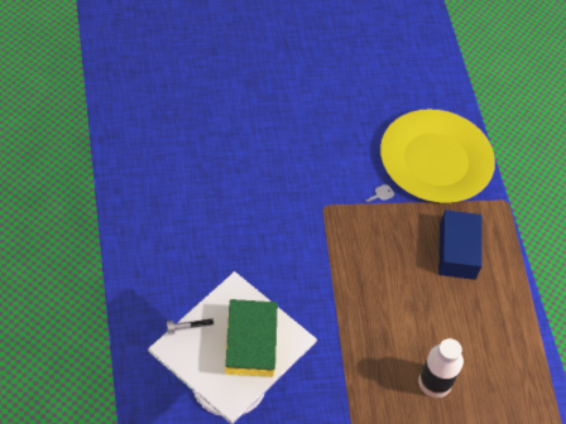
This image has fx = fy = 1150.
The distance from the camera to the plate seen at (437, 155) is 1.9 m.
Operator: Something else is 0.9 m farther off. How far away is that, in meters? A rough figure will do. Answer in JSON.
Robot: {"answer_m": 2.8}
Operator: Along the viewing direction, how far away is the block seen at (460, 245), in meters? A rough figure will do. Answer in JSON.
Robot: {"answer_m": 1.8}
